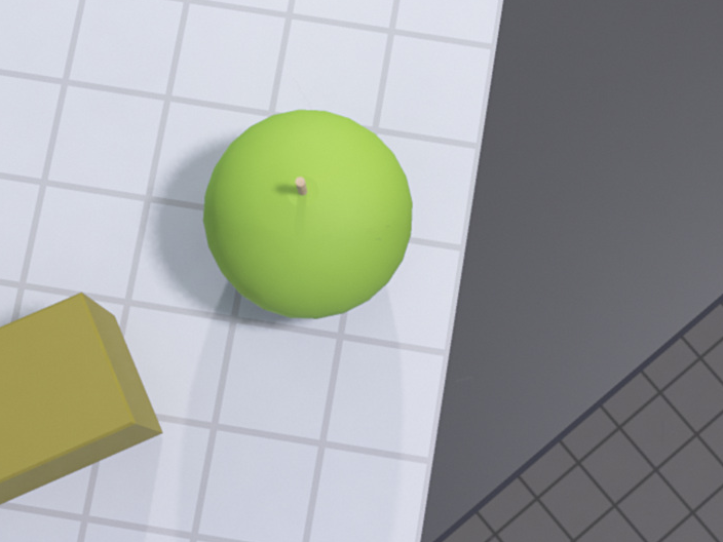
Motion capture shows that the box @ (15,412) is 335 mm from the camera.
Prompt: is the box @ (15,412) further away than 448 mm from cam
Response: No

